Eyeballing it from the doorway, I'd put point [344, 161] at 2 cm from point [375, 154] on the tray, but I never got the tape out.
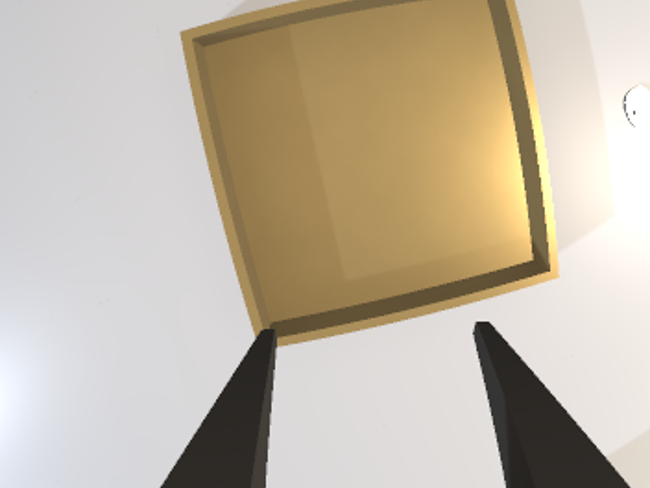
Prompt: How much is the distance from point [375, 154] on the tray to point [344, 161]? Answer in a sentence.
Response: The straight-line distance between point [375, 154] on the tray and point [344, 161] is 1.9 cm.

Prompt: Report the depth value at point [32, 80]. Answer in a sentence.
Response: Measured from the camera, point [32, 80] is 24.4 cm away.

